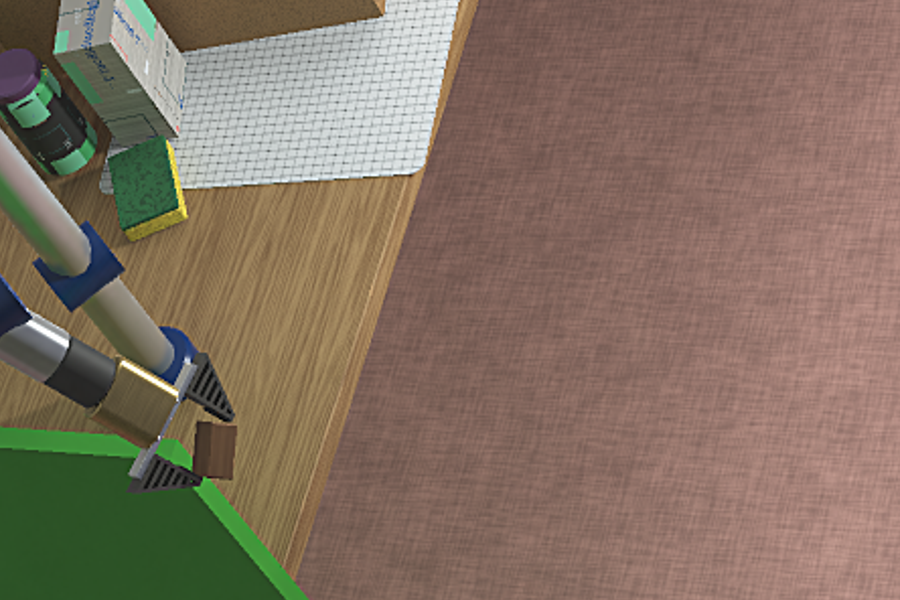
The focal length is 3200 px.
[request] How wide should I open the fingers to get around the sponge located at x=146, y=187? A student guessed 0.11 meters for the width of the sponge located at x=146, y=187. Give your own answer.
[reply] 0.07 meters
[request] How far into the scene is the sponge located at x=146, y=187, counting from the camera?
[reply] 3.15 meters
